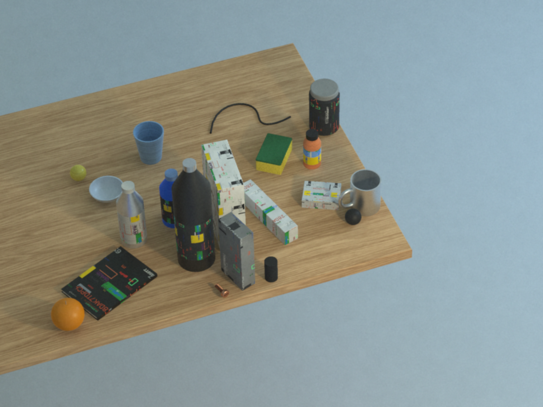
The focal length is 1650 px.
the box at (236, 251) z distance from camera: 3.7 m
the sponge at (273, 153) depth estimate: 4.04 m
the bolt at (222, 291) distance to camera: 3.76 m
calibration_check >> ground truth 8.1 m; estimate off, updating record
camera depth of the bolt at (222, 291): 8.1 m
